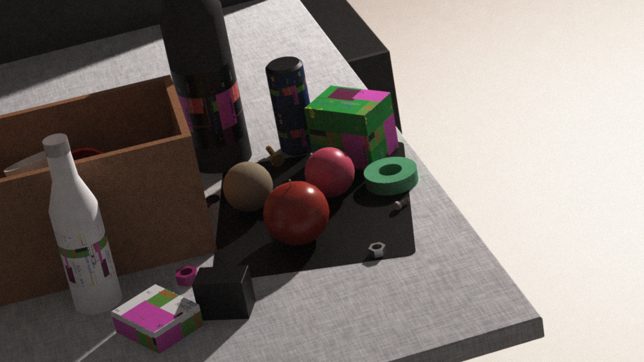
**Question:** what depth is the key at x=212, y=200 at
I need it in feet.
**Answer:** 7.1

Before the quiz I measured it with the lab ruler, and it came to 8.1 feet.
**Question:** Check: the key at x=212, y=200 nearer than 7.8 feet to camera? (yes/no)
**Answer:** no

